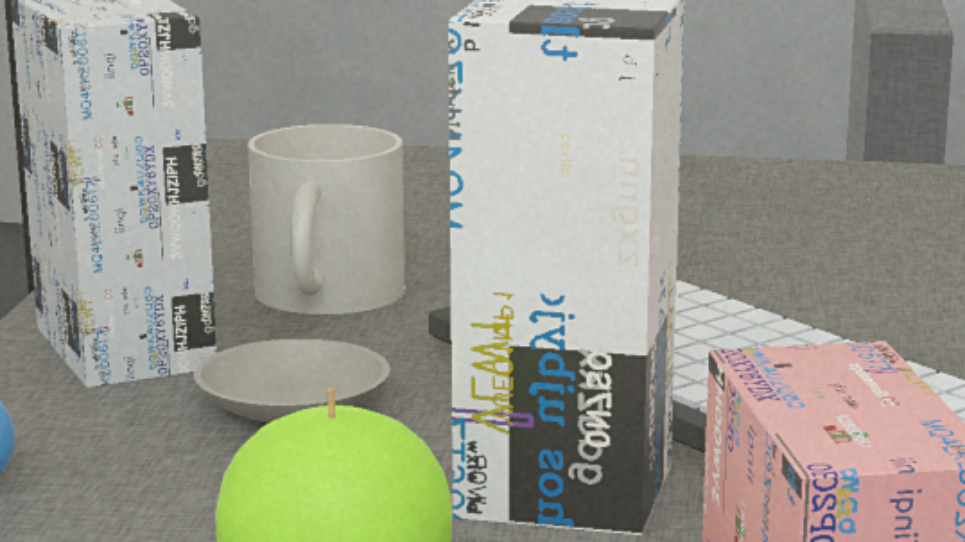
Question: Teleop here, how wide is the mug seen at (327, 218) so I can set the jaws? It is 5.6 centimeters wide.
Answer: 5.6 centimeters.

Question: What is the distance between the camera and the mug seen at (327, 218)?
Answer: About 78.7 centimeters.

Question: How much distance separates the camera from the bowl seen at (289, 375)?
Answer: About 72.7 centimeters.

